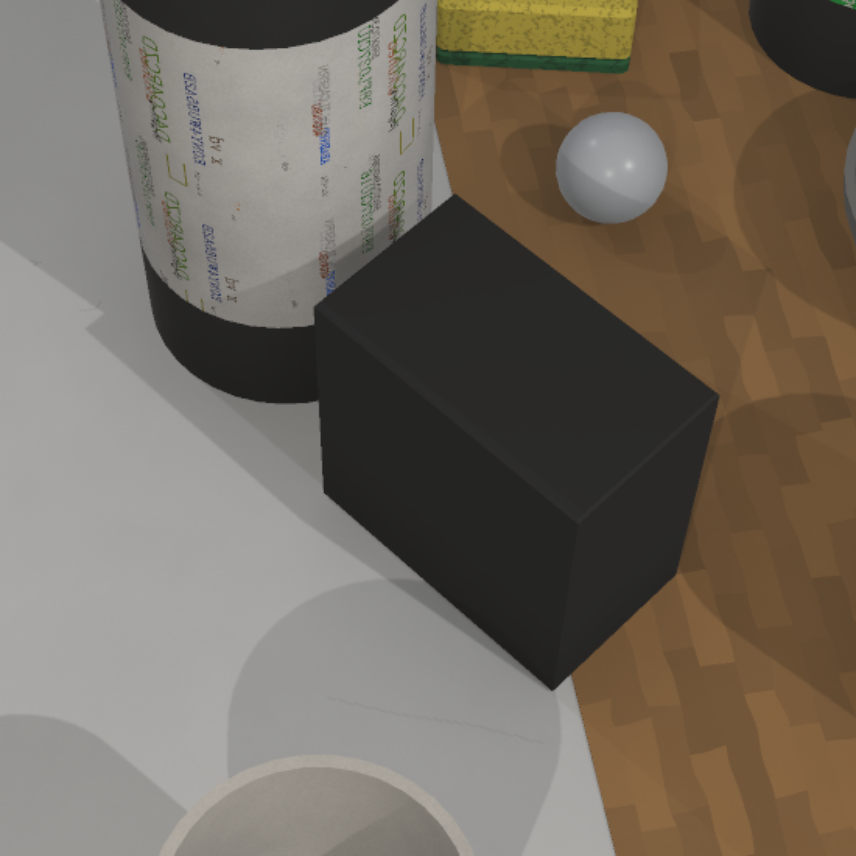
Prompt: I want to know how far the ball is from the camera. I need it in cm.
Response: 63.6

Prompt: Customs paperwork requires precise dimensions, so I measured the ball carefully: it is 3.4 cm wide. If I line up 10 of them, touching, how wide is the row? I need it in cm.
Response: 34

